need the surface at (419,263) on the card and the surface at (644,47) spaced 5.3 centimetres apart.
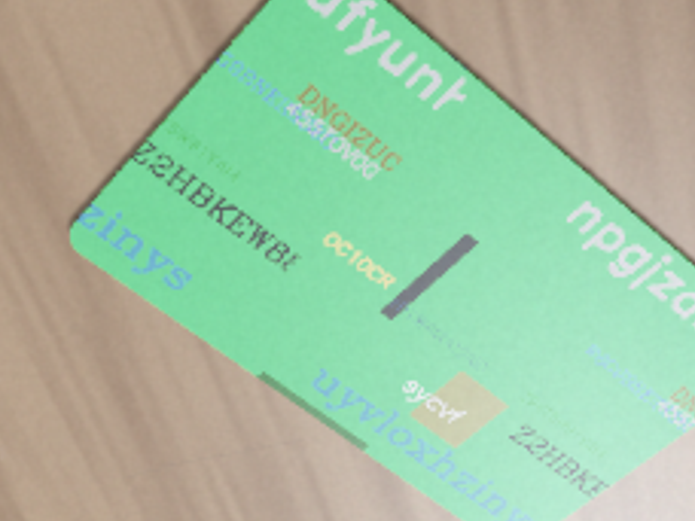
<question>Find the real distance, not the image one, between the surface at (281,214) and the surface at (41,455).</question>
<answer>5.9 centimetres</answer>
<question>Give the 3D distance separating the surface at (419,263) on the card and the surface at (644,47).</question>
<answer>4 centimetres</answer>
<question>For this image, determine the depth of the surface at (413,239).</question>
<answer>15.8 centimetres</answer>
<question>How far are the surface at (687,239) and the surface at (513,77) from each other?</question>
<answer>3.3 centimetres</answer>
